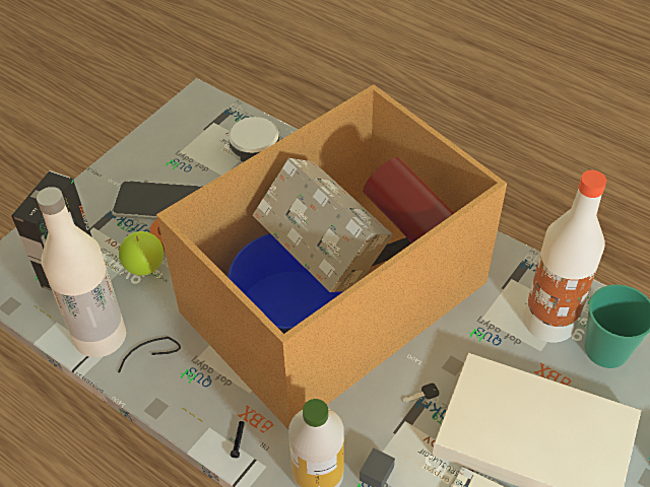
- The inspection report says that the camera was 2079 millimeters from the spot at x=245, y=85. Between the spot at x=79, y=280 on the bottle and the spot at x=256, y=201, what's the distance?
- 198 millimeters
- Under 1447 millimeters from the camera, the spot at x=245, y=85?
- No
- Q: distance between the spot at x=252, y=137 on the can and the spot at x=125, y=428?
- 658 millimeters
